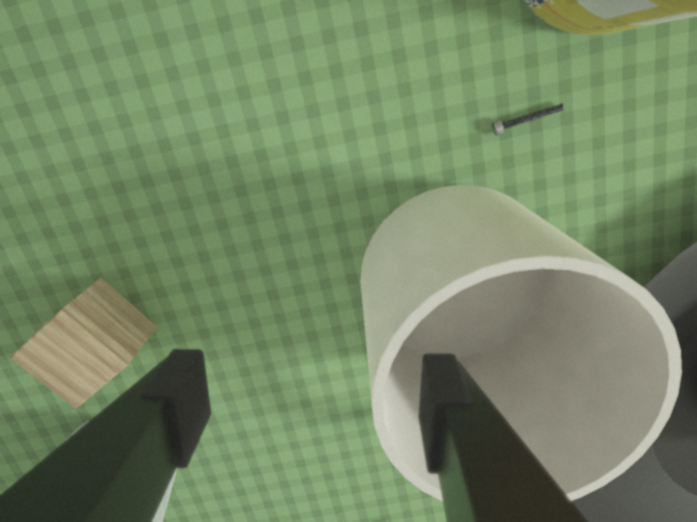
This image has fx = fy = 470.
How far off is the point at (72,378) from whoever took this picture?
0.179 m

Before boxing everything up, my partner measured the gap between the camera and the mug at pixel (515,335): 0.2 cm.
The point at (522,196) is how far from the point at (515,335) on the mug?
0.061 m

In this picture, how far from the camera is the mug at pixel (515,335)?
That 0.2 cm doesn't fit this picture. I'd estimate 0.204 m.

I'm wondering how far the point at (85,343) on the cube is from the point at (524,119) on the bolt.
0.183 m

